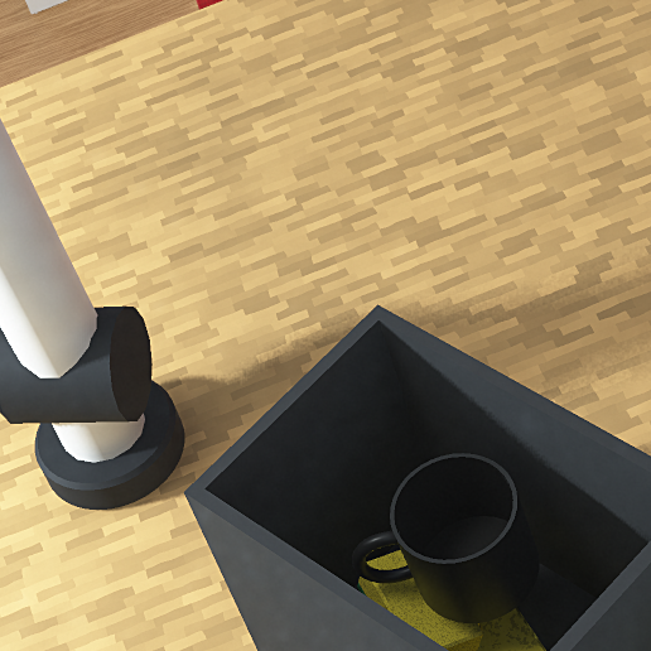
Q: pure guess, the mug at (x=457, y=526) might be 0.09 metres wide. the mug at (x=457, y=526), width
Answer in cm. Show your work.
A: Distance from the camera ≈ 157.0 cm
Endpoints: (393, 502), (538, 573)
Size in pixels = √((538 − 393)² + (573 − 502)²) = 161 px
Focal length ≈ 2240 px
Actual size = distance from the camera × size in pixels ÷ focal length = 157.0 × 161 ÷ 2240 = 11.3 cm
